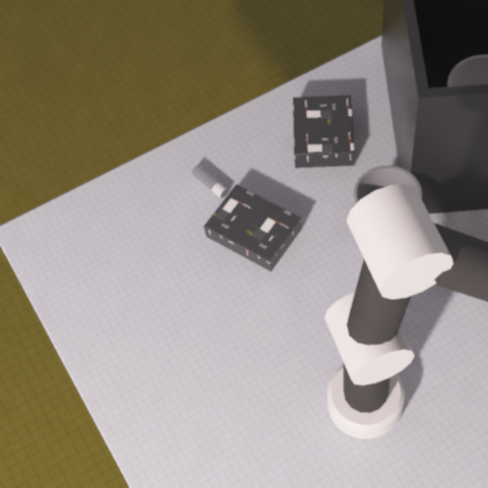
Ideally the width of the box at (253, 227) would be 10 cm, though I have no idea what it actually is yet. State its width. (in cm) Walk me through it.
Distance ≈ 111.7 cm
Edges: (218, 208), (288, 246)
Apparent span = √((288 − 218)² + (246 − 208)²) = 80 px
Focal length ≈ 980 px
Actual span = distance × apparent span / focal length = 111.7 × 80 / 980 = 9.1 cm
